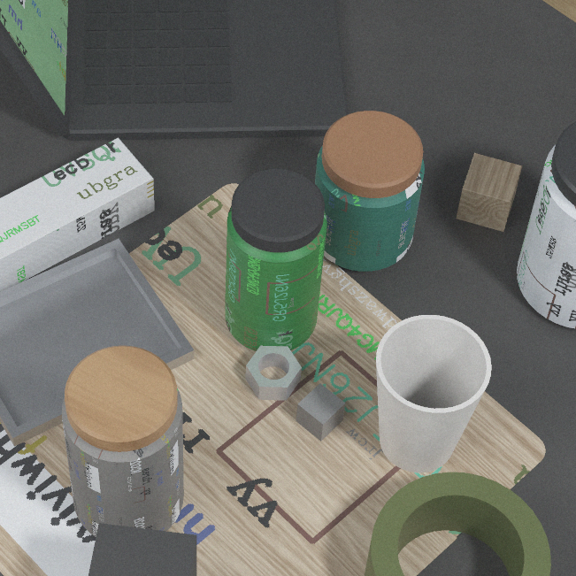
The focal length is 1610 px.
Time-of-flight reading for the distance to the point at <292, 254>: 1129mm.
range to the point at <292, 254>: 1129mm.
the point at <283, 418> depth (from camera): 1202mm.
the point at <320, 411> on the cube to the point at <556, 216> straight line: 223mm.
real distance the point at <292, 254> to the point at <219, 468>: 170mm.
